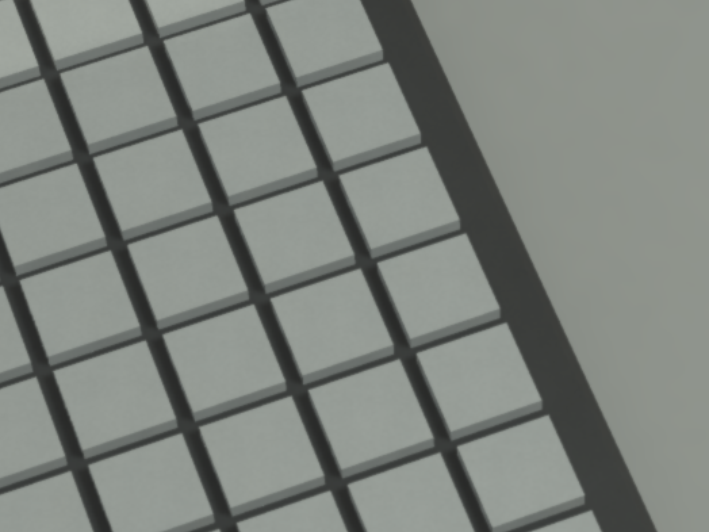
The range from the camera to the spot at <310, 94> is 629 mm.
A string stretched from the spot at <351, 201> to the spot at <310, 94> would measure 23 mm.
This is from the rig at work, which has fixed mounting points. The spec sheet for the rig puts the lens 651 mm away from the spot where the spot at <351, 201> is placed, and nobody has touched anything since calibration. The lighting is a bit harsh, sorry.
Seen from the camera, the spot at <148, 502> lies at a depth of 621 mm.
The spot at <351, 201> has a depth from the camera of 651 mm.
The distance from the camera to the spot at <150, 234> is 653 mm.
